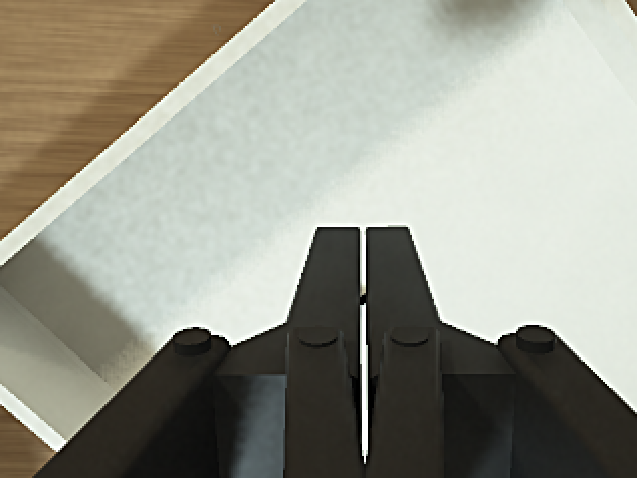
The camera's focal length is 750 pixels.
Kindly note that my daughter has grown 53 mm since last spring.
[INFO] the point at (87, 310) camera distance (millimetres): 220
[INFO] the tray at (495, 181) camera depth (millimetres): 207
